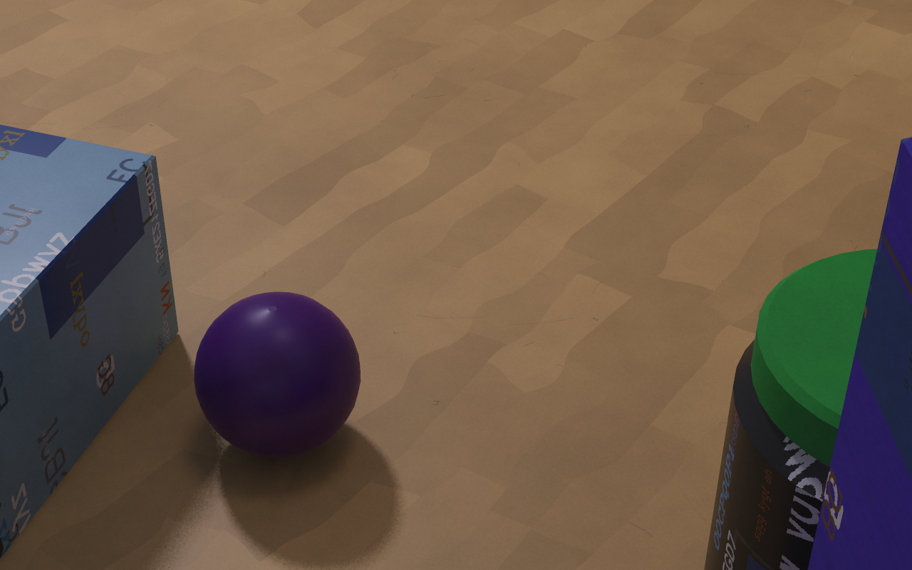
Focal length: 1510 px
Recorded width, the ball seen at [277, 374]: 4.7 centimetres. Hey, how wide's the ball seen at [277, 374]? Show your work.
True size ≈ 4.7 cm (from the question)
Answer: 4.7 cm
